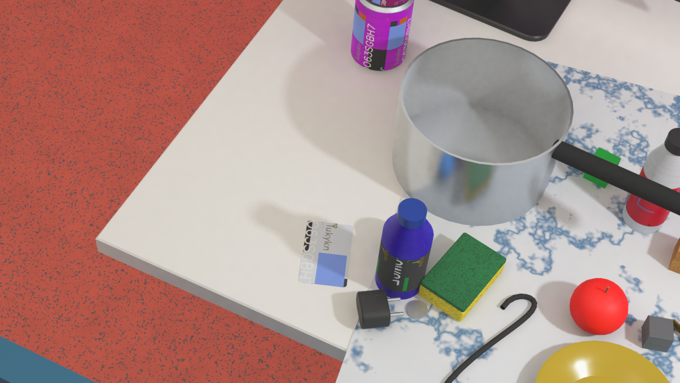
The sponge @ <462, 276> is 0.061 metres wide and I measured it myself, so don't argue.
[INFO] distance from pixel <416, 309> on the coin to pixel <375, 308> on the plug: 0.056 metres
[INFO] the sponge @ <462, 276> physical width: 0.061 metres
